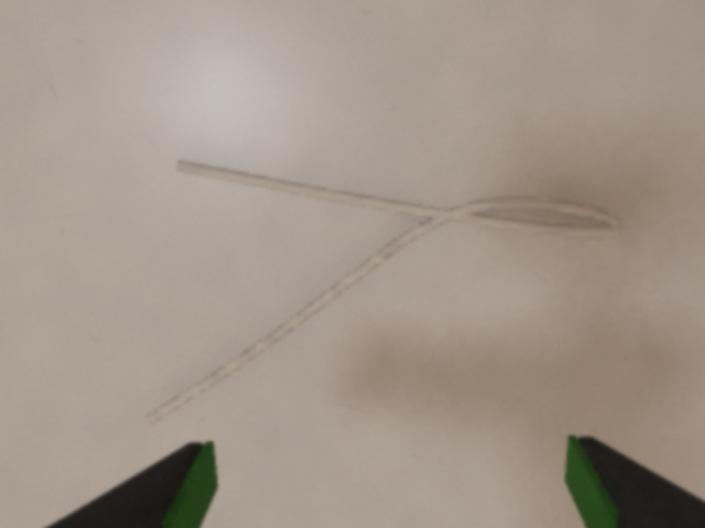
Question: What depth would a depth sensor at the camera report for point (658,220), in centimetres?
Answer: 38.3

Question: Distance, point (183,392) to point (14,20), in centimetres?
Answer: 21.8

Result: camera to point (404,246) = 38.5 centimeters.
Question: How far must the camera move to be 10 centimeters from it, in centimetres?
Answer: 28.5

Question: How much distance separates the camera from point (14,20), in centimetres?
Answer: 36

